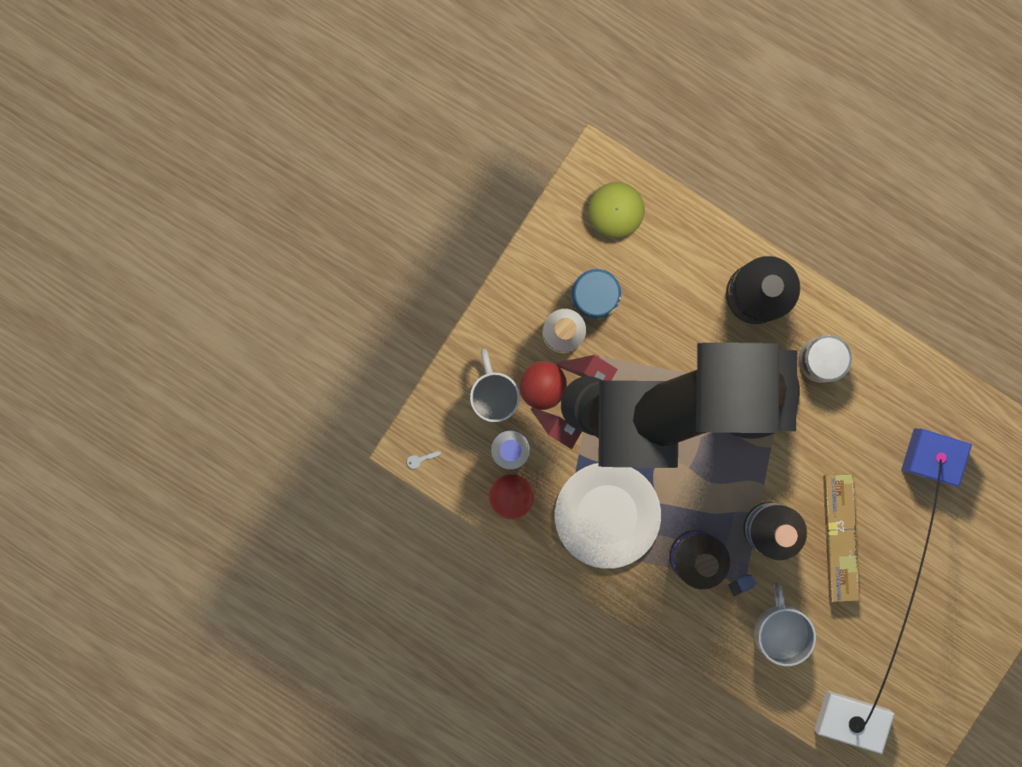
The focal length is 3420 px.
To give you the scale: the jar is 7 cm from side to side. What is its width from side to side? 7 cm.
